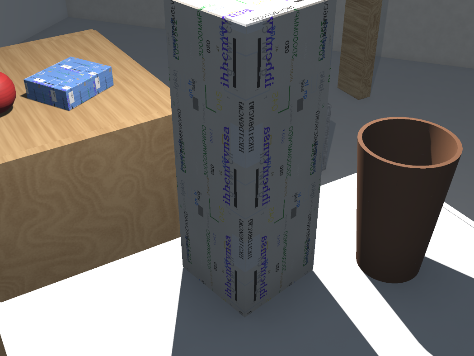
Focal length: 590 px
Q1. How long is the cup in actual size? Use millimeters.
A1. 119

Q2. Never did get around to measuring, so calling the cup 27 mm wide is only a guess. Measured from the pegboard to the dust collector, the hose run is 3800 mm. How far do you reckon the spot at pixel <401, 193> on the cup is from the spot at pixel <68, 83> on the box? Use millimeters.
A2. 525

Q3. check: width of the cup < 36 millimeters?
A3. no

